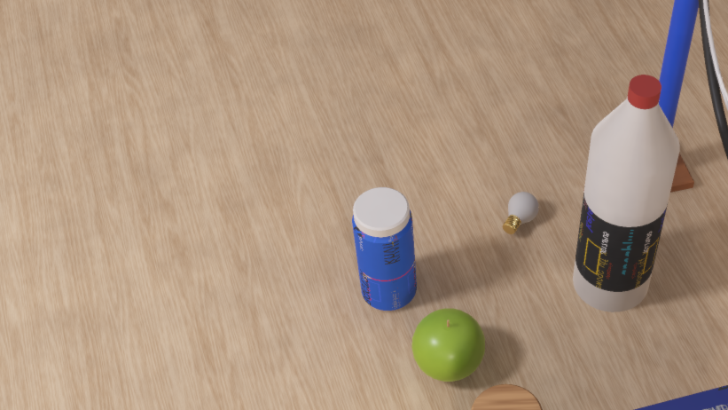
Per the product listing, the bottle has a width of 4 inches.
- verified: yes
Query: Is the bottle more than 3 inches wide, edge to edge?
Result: Yep
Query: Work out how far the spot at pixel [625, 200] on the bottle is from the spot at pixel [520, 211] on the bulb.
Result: 11 inches
